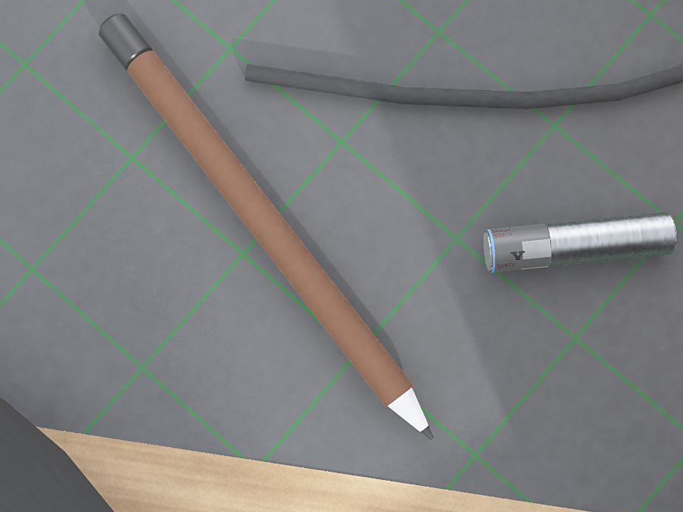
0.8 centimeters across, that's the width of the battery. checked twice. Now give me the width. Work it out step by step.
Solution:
True span ≈ 0.8 cm (as stated)
No estimate is needed, so the answer is 0.8 cm.
